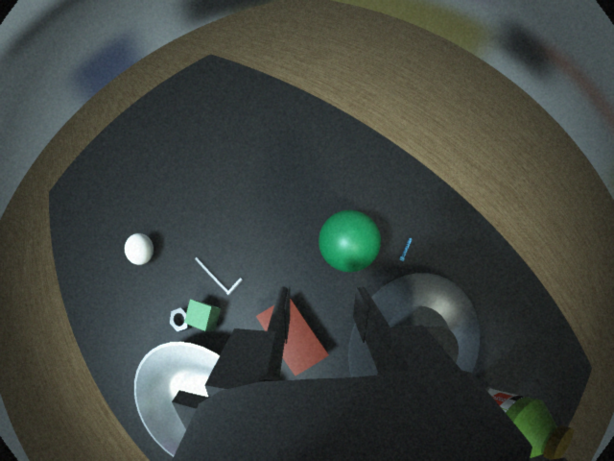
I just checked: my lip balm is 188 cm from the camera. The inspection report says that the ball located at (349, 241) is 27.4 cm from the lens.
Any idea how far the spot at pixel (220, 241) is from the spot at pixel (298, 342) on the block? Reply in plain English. In the real scene, the spot at pixel (298, 342) on the block and the spot at pixel (220, 241) are separated by 20.6 cm, point to point.
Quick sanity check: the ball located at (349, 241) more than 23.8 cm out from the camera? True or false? true
